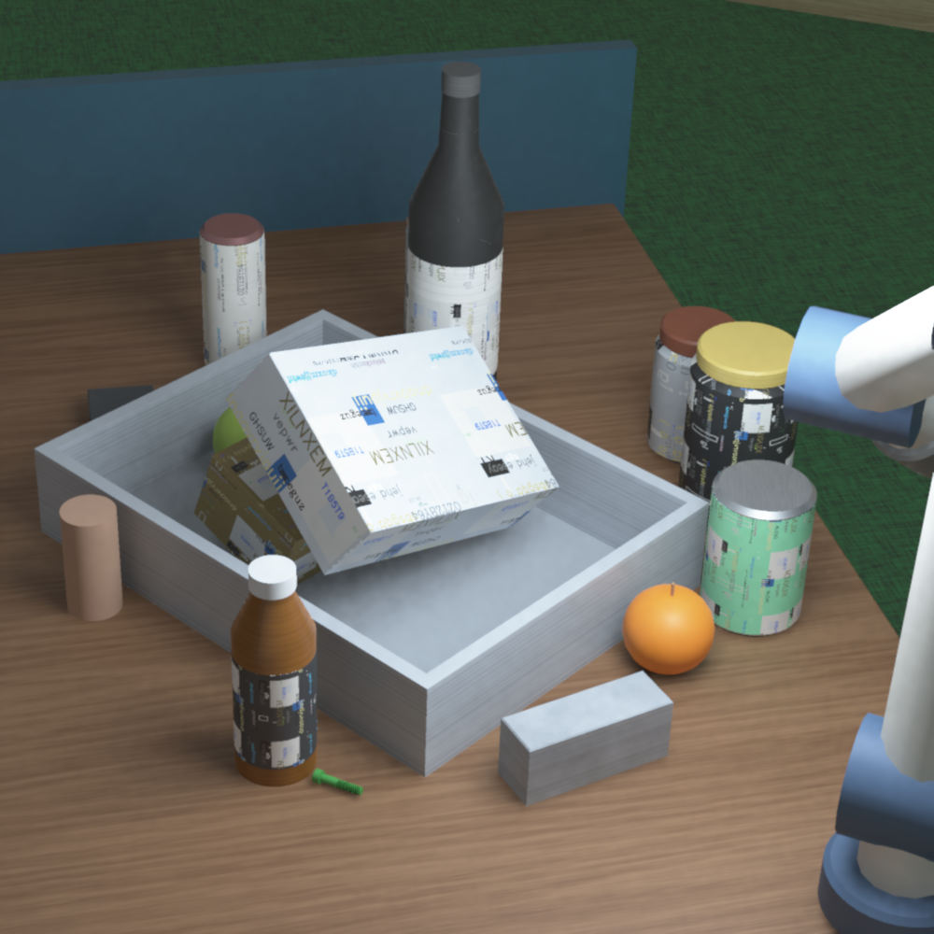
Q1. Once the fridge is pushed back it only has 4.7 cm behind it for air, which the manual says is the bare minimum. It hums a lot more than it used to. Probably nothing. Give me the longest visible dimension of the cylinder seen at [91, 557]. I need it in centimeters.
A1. 9 cm

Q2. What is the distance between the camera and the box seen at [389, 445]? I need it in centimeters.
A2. 153 cm

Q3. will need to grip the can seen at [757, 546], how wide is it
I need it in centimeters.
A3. 7 cm

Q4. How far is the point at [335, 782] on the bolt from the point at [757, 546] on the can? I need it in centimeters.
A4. 34 cm

